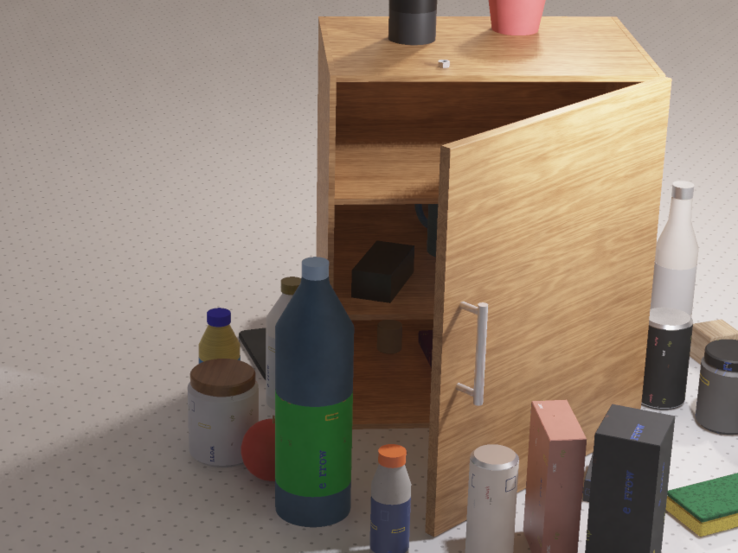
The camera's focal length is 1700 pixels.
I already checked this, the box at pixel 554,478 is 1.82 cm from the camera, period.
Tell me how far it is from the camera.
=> It looks closer to 1.82 m, so I'd double-check that 1.82 cm.
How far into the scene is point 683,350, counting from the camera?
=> 2.2 m.
